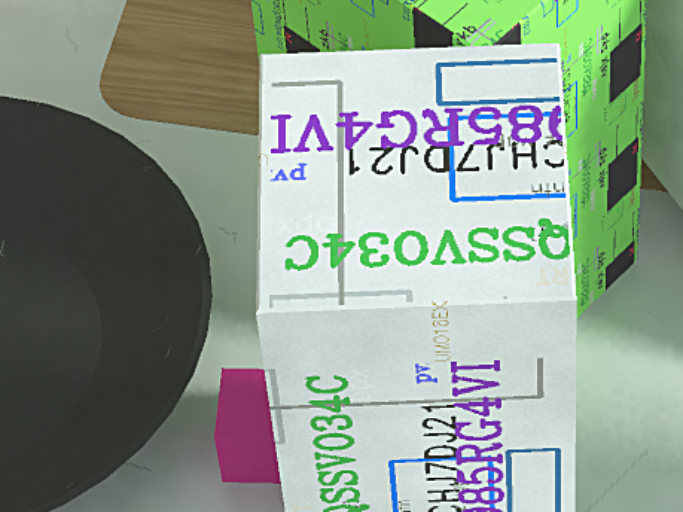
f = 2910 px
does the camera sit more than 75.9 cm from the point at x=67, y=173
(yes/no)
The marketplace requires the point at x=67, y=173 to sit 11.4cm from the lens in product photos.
Yes

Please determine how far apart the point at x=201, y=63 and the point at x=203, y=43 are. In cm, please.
Approximately 0.8 cm

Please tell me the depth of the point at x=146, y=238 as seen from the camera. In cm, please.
Approximately 91.8 cm

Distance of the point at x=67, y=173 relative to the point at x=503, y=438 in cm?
Approximately 27.1 cm

